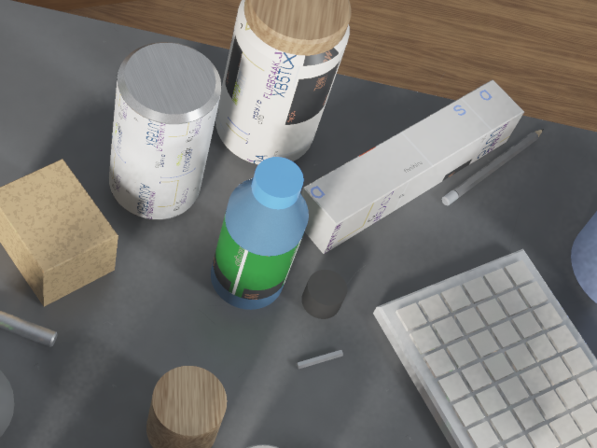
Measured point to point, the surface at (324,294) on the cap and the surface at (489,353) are 122 mm apart.
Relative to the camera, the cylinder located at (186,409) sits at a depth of 643 mm.
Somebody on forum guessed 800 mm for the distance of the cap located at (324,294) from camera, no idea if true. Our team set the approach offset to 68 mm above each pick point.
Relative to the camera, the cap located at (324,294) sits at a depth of 734 mm.
